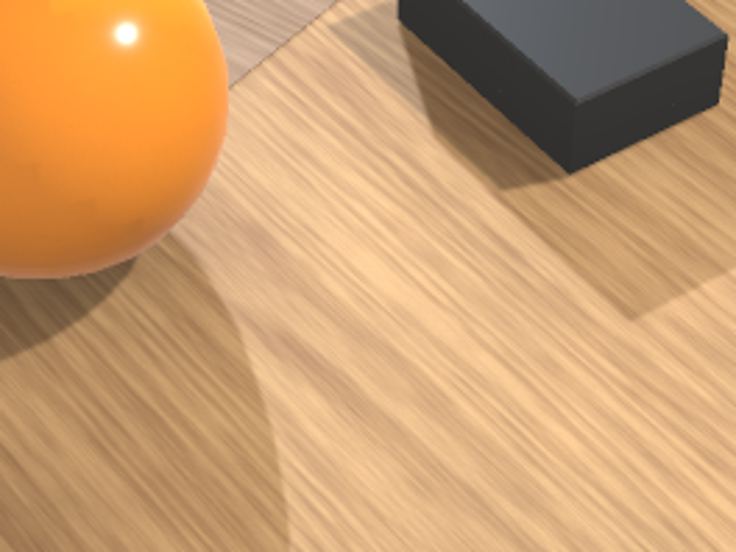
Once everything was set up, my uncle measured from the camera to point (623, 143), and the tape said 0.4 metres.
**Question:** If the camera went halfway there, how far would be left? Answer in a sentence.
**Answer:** That comes to 0.2 metres.

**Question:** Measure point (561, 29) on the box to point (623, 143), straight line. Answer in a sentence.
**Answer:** Measured point to point, point (561, 29) on the box and point (623, 143) are 0.023 metres apart.

